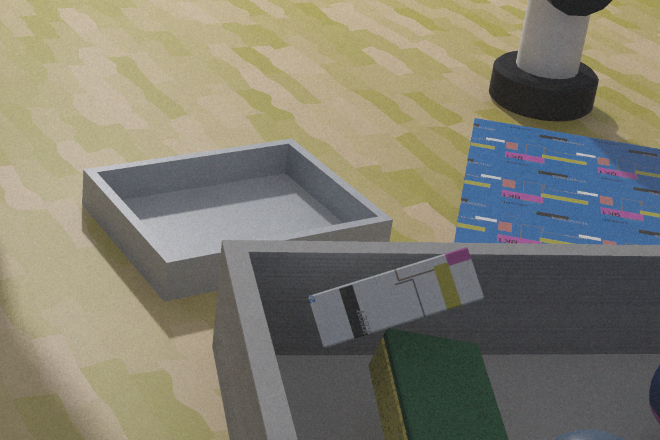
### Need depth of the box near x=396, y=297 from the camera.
That's 64.6 cm.

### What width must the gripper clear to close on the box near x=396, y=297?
I'd put it at 2.8 cm.

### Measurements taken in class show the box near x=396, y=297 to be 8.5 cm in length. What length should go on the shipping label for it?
The stated value is 8.5 cm.

